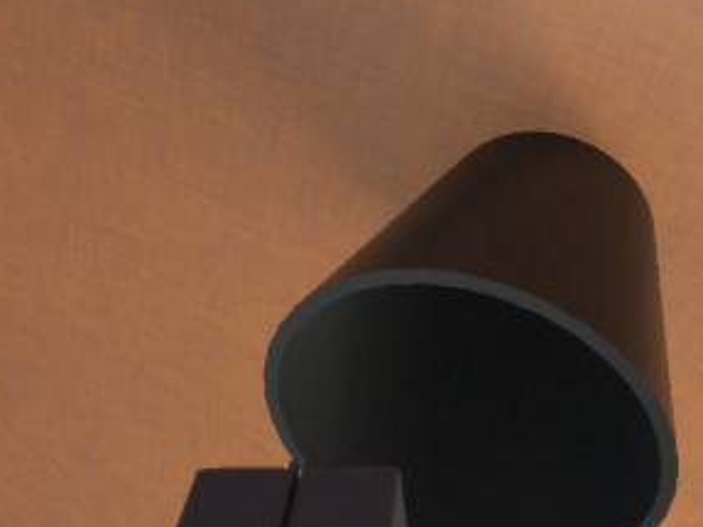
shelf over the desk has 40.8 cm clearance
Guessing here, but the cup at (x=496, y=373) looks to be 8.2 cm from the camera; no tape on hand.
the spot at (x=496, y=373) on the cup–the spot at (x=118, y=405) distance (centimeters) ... 17.6
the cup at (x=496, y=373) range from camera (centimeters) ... 21.1
